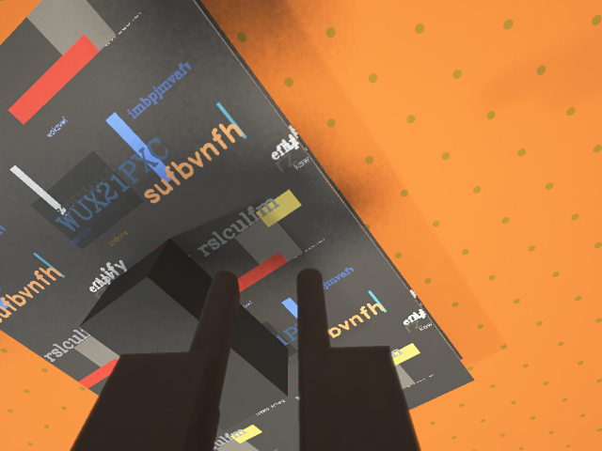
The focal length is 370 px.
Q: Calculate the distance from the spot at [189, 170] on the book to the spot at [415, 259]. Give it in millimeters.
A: 115 millimetres
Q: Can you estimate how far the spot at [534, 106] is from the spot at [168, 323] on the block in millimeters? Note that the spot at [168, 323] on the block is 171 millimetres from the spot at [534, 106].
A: 171 millimetres
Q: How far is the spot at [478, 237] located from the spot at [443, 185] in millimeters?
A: 35 millimetres
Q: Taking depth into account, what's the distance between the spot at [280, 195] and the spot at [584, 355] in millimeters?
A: 209 millimetres
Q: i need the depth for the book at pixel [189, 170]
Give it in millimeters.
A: 145 millimetres
